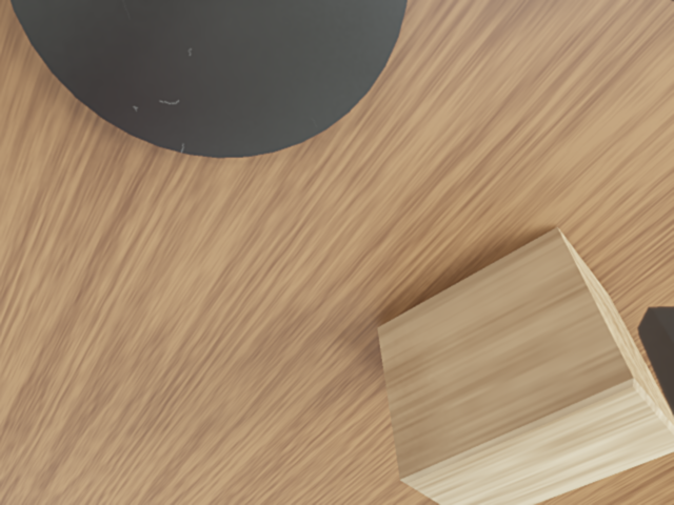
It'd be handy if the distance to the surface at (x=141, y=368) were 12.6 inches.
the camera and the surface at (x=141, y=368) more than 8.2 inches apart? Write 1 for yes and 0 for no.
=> 1
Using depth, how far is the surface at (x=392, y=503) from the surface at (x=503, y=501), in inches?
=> 5.8
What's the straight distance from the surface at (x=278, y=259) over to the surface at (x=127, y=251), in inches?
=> 1.9
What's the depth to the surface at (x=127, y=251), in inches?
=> 8
